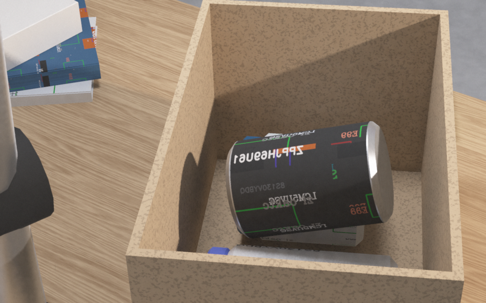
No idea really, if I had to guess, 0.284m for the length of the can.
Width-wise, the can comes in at 0.072m.
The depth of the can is 0.704m.
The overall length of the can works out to 0.124m.
